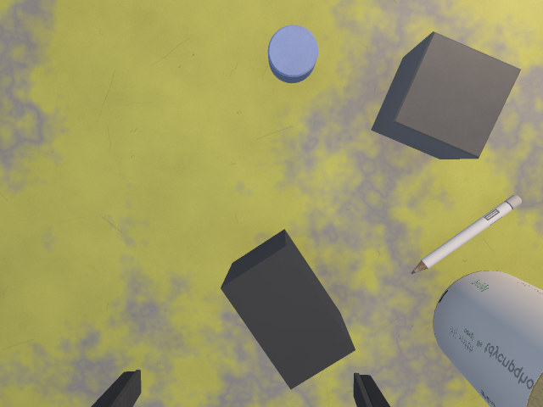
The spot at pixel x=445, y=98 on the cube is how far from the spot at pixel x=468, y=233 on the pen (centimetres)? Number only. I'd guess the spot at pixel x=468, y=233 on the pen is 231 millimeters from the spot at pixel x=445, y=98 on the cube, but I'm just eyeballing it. 10.1
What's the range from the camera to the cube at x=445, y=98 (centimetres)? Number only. 20.6
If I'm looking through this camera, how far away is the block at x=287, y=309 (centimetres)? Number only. 21.7
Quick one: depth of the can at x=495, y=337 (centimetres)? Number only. 20.1
